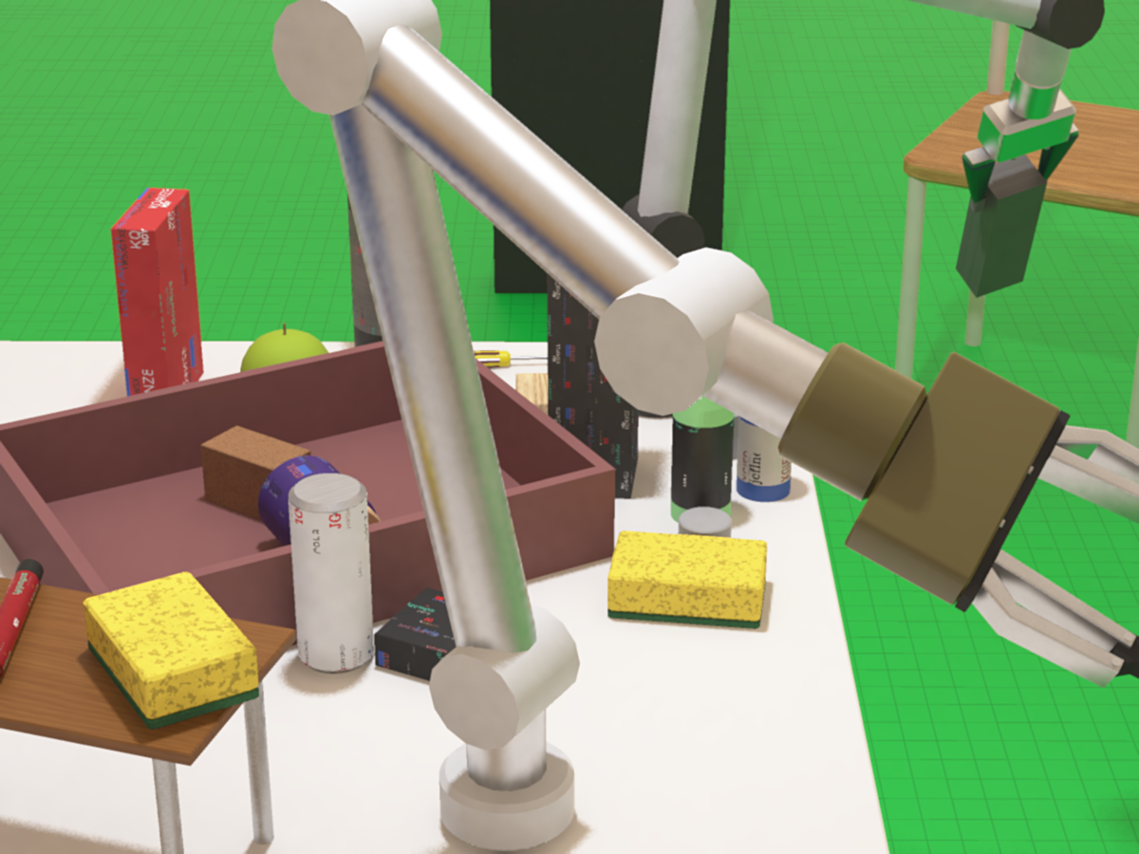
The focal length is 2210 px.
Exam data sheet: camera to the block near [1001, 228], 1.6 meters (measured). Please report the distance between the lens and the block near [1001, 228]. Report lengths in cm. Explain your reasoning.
Distance: about 160.0 cm (given)
There's nothing to calculate: the depth is 160.0 cm.
